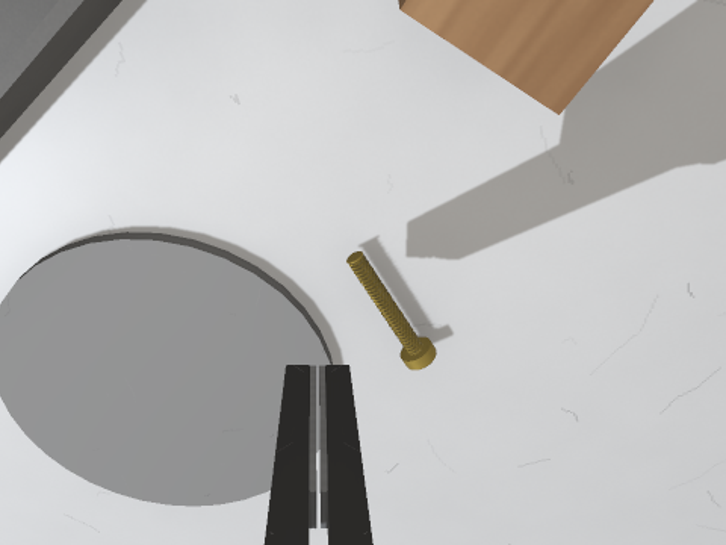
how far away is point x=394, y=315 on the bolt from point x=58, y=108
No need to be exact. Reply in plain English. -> Around 10 centimetres, point to point.
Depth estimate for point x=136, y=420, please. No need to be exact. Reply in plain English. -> 21 centimetres, roughly.
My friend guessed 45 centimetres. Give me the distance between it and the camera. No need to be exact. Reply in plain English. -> That's 21 centimetres.
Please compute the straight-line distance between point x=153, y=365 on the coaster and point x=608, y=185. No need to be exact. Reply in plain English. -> Around 13 centimetres, point to point.
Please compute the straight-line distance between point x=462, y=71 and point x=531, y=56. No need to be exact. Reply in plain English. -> Estimated: 4 centimetres.
